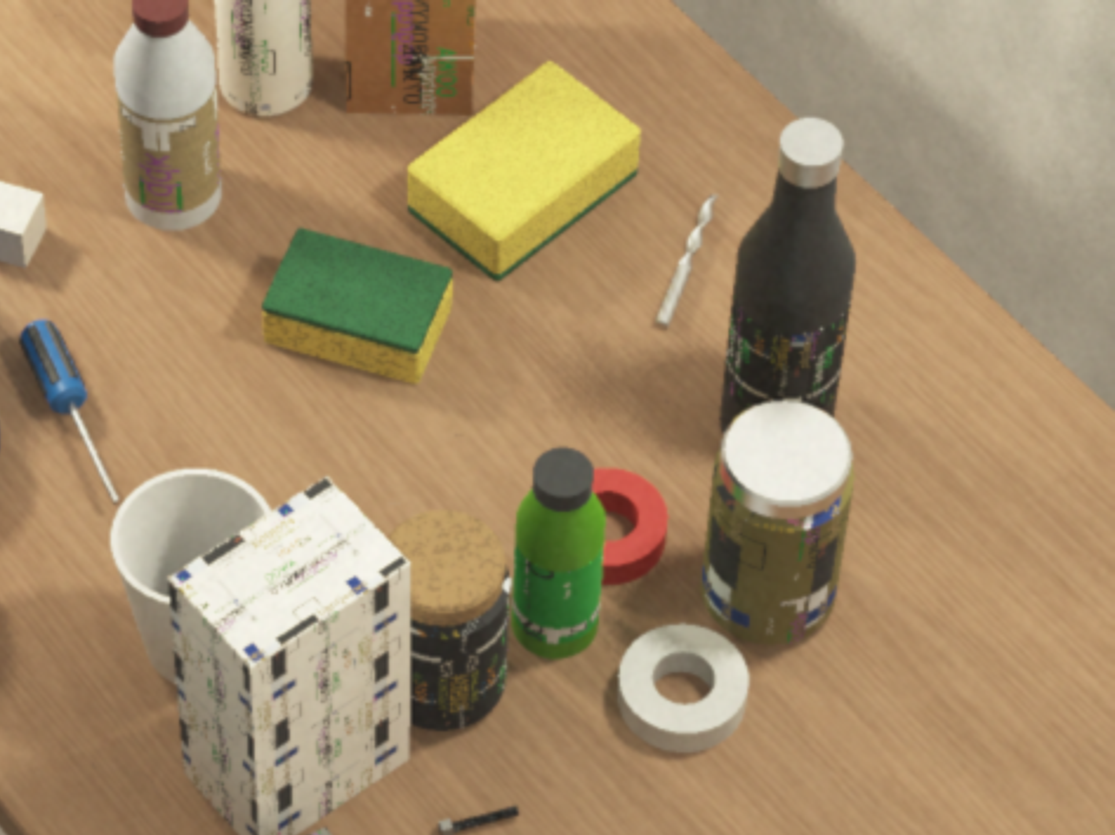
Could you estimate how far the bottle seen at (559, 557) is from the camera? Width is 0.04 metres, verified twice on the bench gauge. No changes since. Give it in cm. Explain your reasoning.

True span ≈ 4.0 cm (given)
Endpoints: (514, 551), (601, 554)
Span in the image = √((601 − 514)² + (554 − 551)²) = 87 px
Focal length ≈ 4180 px
Distance from the camera = focal length × true span ÷ span in the image = 4180 × 4.0 ÷ 87 = 192.2 cm
